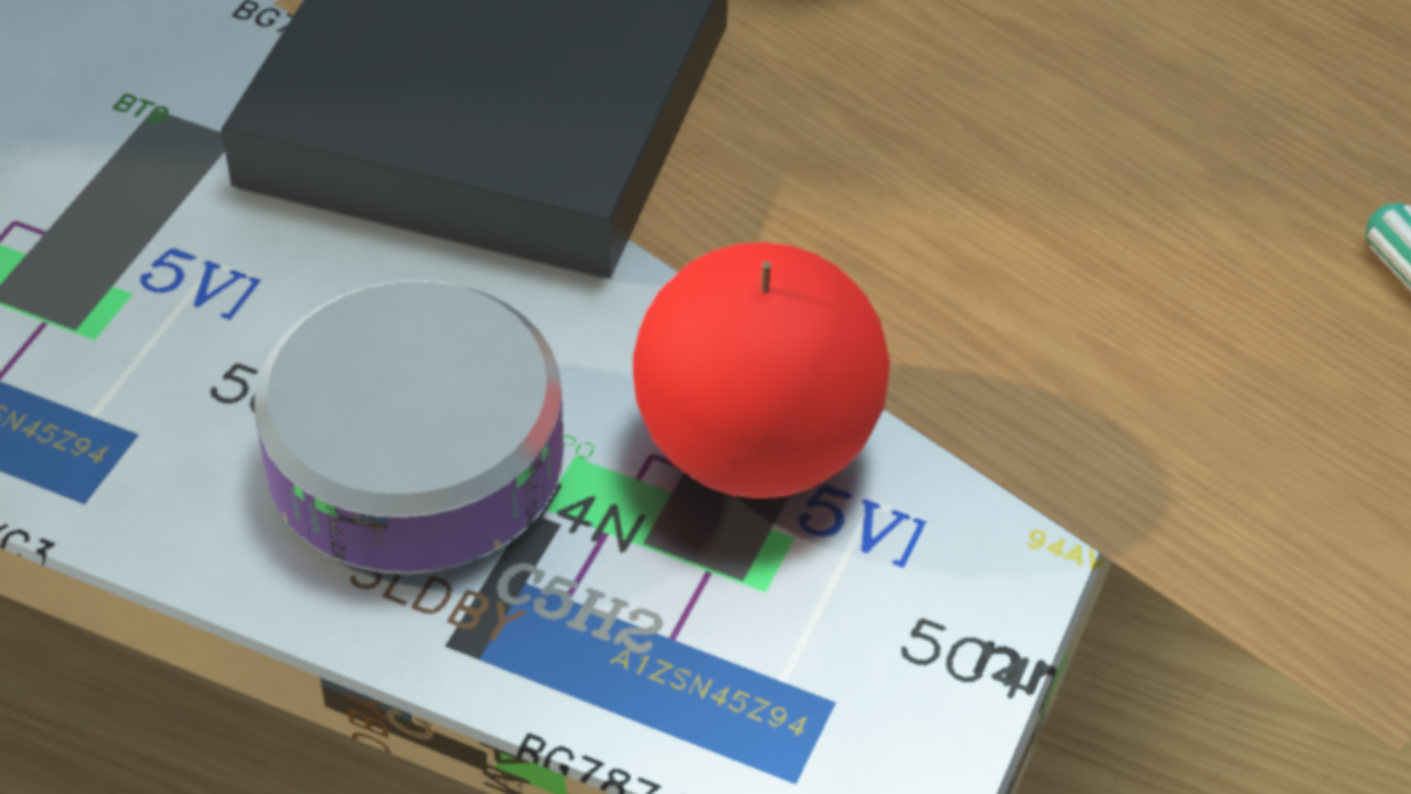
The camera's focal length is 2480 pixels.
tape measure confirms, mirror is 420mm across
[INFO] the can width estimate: 82mm
